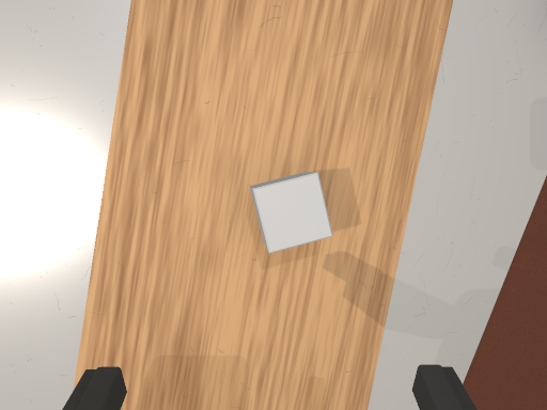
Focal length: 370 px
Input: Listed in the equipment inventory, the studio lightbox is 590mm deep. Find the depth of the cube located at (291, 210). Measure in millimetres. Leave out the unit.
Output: 226
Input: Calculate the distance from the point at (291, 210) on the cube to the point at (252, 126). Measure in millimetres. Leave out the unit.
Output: 73
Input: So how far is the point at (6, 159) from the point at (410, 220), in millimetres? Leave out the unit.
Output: 289
